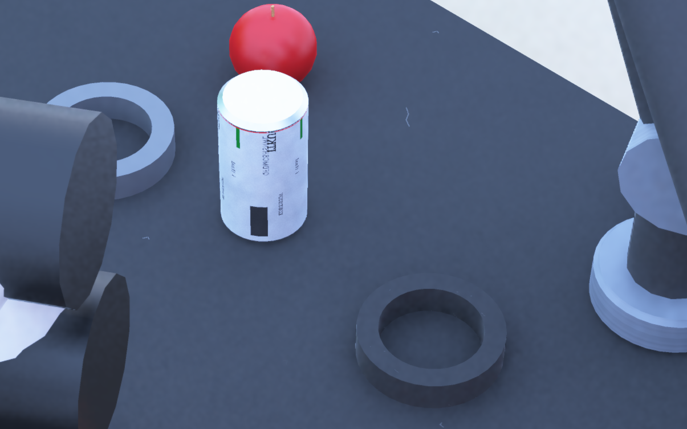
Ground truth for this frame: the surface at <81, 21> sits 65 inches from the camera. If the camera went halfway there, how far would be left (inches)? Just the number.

32.5

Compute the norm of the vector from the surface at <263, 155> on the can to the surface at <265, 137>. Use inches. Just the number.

0.7

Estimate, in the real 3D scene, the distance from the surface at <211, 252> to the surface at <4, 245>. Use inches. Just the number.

18

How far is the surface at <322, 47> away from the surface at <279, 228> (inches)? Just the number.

9.1

